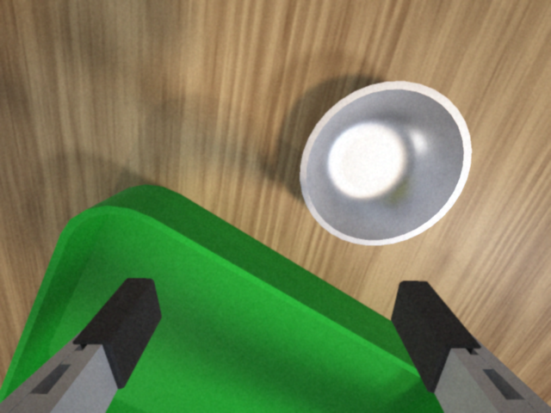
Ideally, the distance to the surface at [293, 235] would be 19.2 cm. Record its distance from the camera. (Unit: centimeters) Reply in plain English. The camera is 16.6 cm from the surface at [293, 235].
